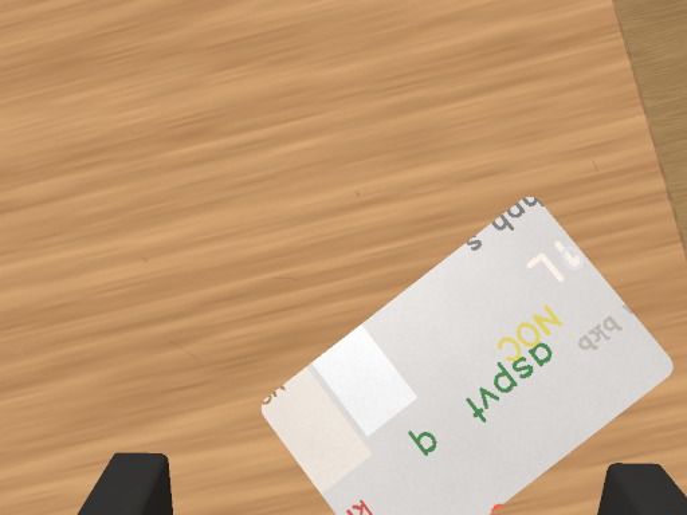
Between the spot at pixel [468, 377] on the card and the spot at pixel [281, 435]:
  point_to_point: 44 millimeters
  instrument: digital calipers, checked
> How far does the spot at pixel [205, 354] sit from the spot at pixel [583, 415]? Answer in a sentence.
Taking depth into account, the spot at pixel [583, 415] and the spot at pixel [205, 354] are 85 millimeters apart.
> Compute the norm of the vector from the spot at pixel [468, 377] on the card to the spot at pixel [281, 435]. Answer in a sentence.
The distance from the spot at pixel [468, 377] on the card to the spot at pixel [281, 435] is 44 millimeters.
